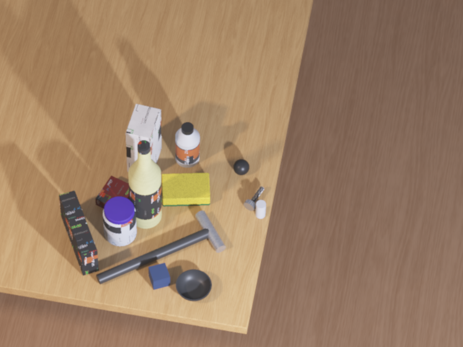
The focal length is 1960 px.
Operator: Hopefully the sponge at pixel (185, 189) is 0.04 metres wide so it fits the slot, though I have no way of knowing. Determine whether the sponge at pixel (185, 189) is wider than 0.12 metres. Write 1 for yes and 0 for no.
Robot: 0
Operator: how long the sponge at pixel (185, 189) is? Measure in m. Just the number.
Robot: 0.11
